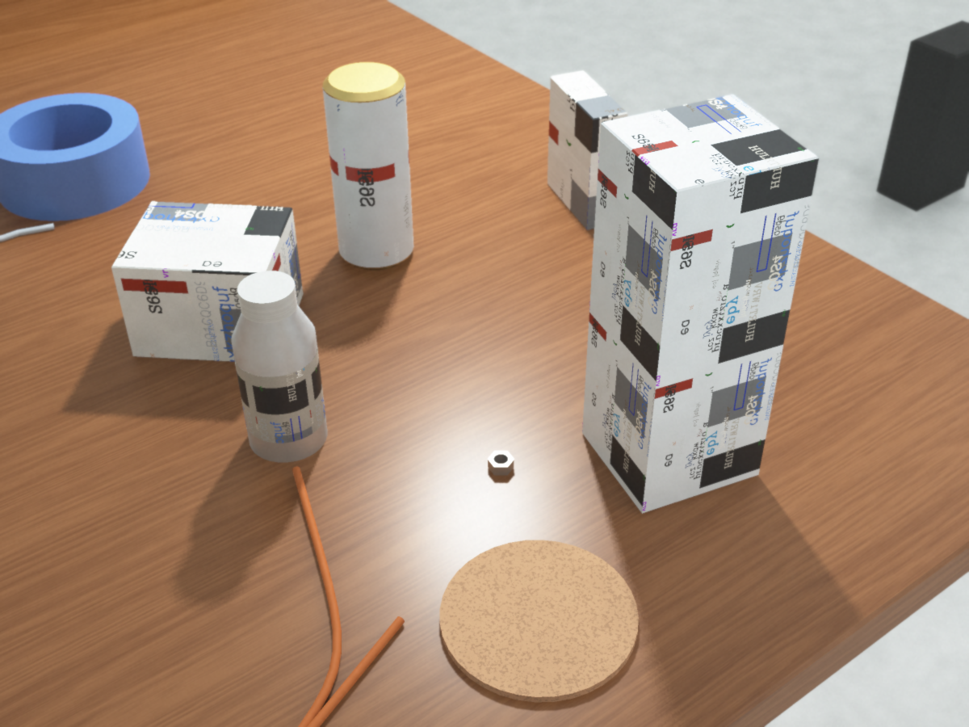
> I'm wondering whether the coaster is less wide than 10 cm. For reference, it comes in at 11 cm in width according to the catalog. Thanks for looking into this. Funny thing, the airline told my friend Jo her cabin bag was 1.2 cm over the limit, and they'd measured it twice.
no
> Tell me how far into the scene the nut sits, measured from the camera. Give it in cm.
The camera is 75.6 cm from the nut.
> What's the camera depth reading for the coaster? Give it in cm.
It's 65.1 cm away.
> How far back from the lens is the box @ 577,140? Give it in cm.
95 cm from the camera.
